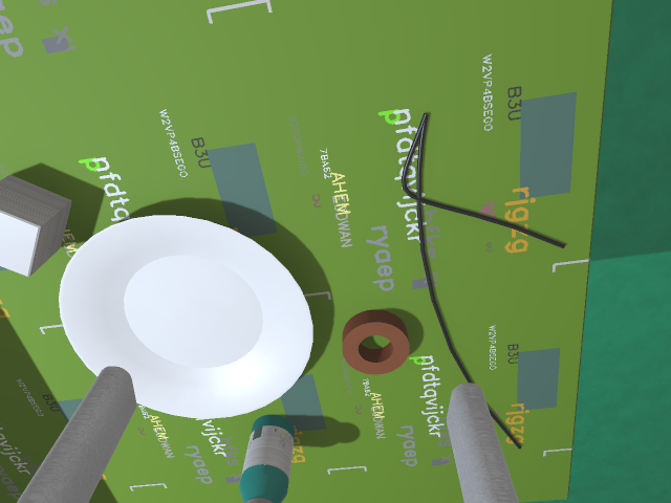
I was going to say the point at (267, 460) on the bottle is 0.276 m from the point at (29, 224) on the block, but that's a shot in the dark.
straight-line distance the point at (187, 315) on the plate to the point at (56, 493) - 0.38 m
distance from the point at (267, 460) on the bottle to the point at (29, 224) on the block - 0.294 m
